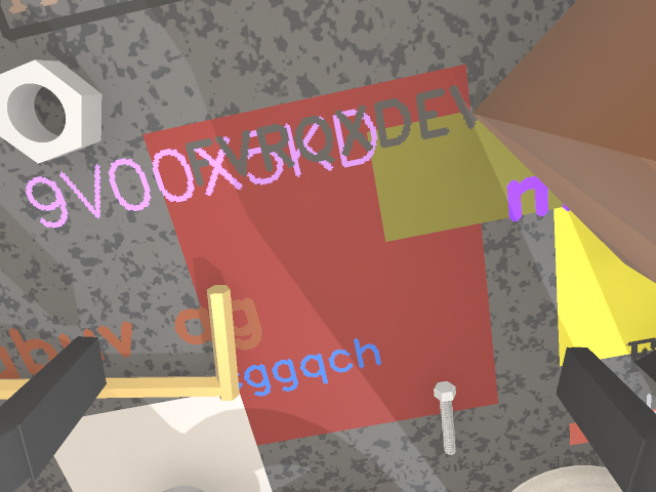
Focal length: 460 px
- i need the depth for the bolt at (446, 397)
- Around 11.2 cm.
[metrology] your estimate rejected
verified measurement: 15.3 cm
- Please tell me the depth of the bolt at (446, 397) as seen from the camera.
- 15.3 cm.
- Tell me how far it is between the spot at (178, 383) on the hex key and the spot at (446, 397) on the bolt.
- Around 8.8 cm.
